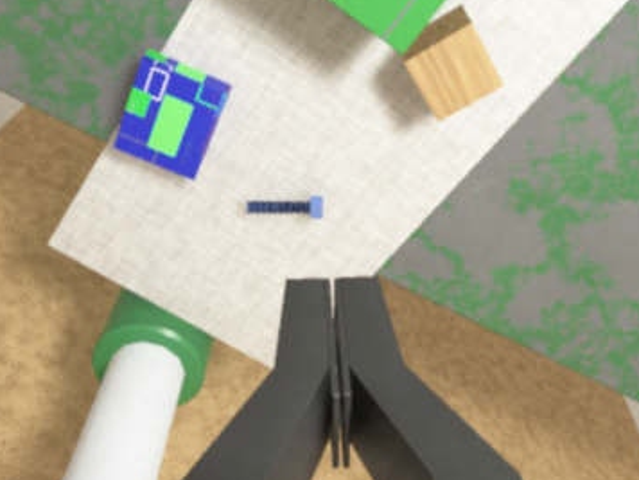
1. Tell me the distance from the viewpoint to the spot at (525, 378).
About 117.8 centimetres.
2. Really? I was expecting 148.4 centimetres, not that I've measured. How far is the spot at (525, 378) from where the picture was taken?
About 117.8 centimetres.
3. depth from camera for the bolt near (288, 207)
About 49.3 centimetres.
